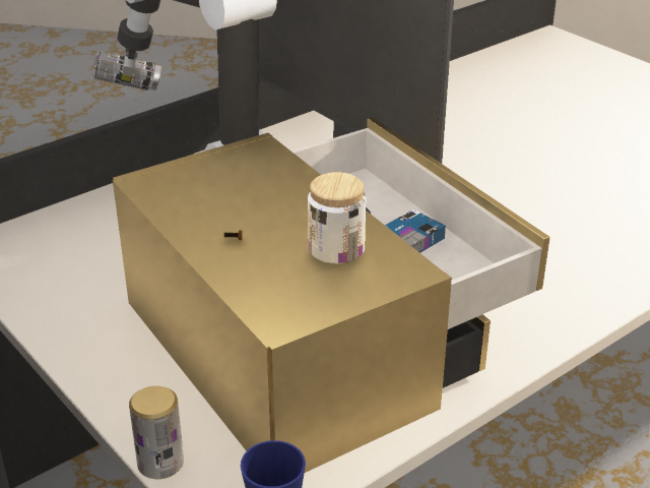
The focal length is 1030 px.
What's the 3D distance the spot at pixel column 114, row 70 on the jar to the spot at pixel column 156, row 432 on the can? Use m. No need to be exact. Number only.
1.1

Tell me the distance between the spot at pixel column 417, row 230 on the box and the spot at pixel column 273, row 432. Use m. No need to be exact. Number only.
0.5

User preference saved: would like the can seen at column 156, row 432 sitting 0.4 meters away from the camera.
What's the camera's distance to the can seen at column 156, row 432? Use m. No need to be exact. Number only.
1.4

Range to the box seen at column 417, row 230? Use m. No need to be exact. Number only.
1.7

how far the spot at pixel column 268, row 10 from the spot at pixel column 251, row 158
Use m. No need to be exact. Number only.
0.3

